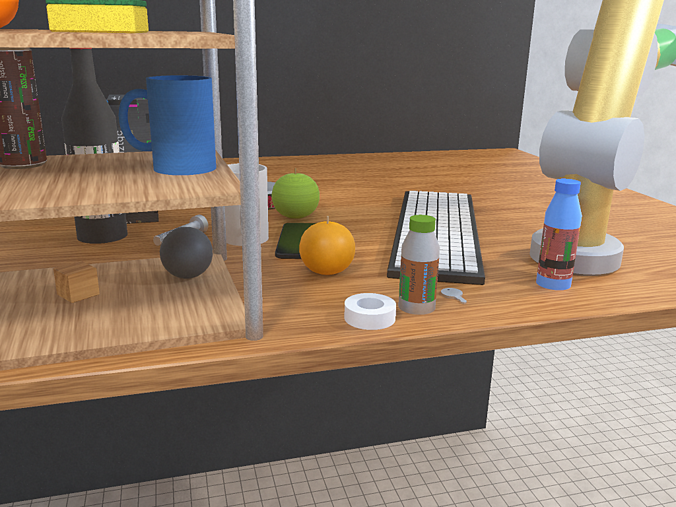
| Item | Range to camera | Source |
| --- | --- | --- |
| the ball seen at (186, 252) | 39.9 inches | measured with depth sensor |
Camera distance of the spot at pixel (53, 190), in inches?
Roughly 32.6 inches.
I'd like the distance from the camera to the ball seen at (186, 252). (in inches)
39.9 inches.
